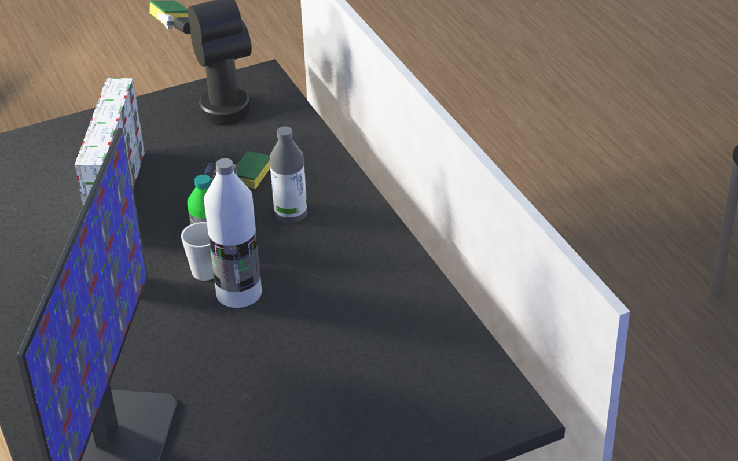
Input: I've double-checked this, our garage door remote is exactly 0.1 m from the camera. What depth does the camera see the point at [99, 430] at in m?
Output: Estimated at 2.37 m.
